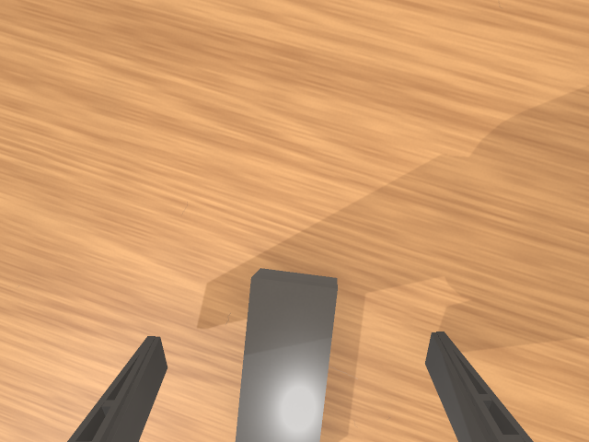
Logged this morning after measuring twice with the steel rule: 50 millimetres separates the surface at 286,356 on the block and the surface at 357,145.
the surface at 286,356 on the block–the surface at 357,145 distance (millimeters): 50
